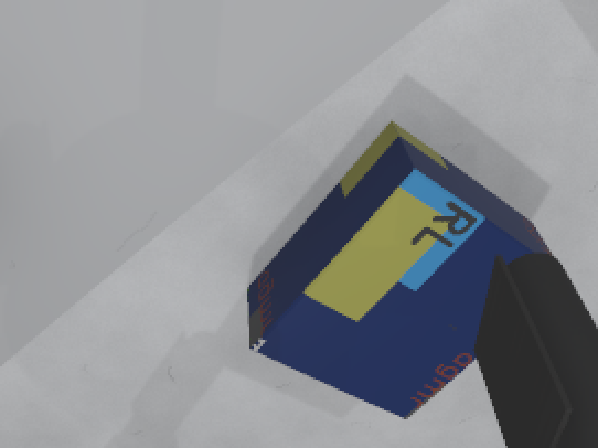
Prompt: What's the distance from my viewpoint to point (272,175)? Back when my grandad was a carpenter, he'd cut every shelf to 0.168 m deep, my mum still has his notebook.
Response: 0.205 m

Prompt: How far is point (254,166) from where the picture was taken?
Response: 0.203 m

